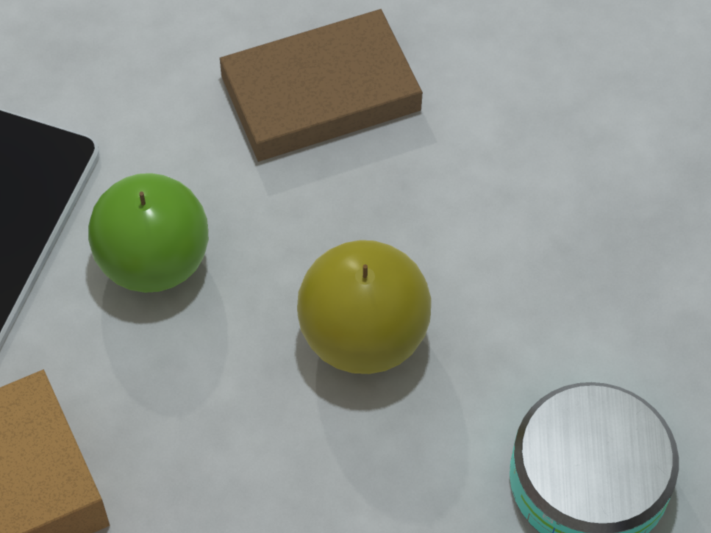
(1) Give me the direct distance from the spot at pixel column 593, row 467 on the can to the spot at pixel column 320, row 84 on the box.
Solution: roughly 28.8 cm
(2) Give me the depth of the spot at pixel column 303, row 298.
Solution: roughly 93 cm
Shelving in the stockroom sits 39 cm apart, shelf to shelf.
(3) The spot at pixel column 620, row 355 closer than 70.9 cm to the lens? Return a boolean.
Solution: false
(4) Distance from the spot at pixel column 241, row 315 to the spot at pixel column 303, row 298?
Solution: roughly 6.2 cm
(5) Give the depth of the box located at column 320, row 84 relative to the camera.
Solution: roughly 103.5 cm
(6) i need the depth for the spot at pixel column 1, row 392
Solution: roughly 91.4 cm
